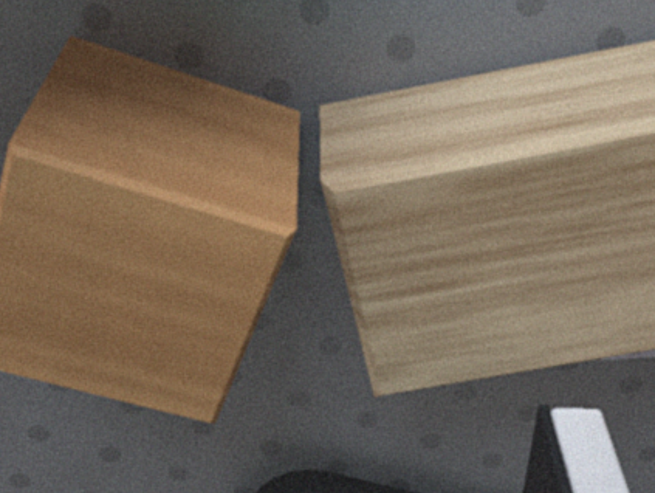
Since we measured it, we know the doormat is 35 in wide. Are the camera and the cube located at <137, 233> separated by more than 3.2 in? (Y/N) Y
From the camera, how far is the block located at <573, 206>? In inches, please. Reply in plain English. I'd say 4.3 in.
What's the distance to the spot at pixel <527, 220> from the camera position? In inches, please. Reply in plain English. The depth is 4.4 in.
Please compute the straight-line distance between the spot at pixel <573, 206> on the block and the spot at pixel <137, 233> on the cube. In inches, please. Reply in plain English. I'd say 1.9 in.
